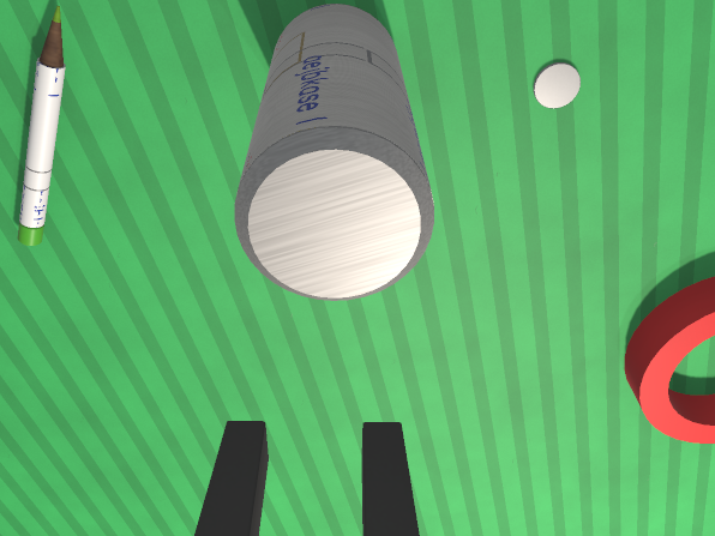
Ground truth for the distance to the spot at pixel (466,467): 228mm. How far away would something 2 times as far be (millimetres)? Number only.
456
